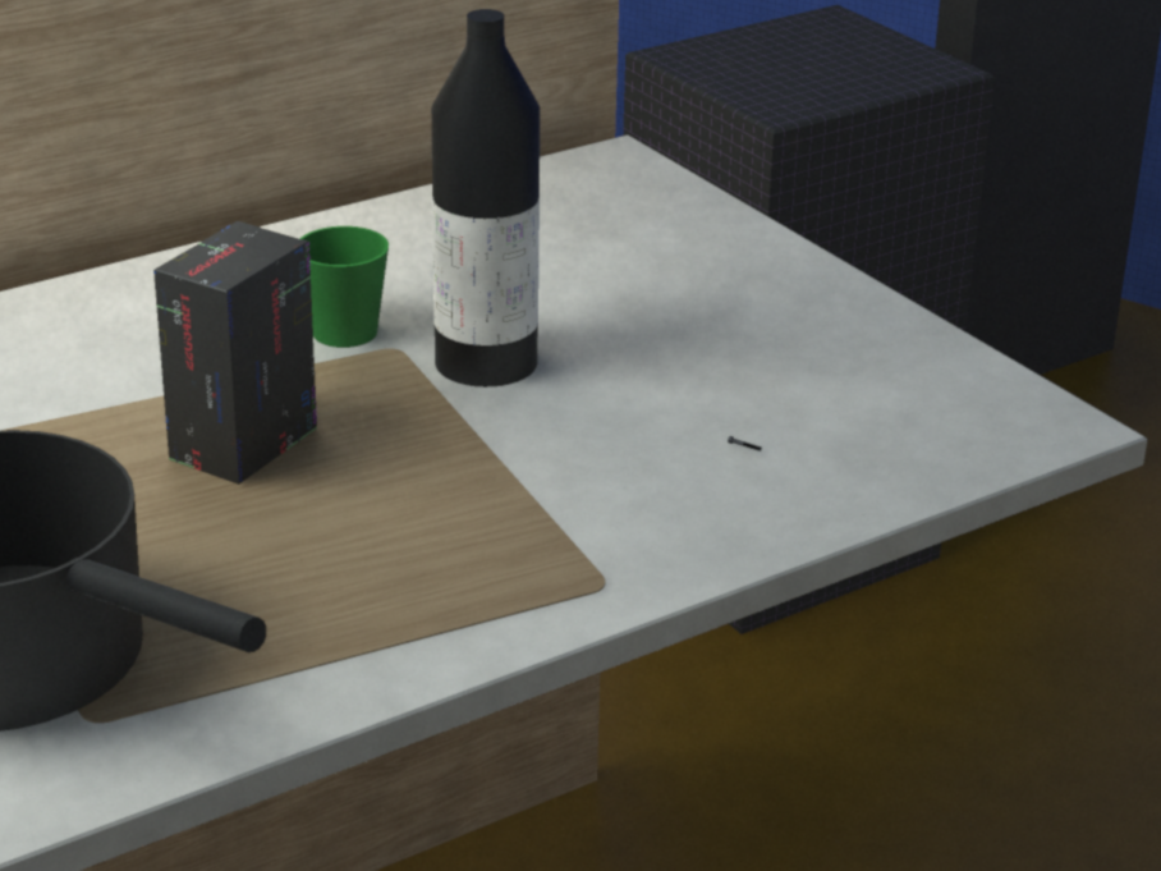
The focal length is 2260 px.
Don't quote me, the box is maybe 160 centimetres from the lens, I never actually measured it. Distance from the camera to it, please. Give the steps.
Physical span ≈ 19.8 cm
Edges: (229, 226), (245, 480)
Span in the image = √((245 - 229)² + (480 - 226)²) = 255 px
Distance = focal length × physical span / span in the image = 2260 × 19.8 / 255 = 175.5 cm
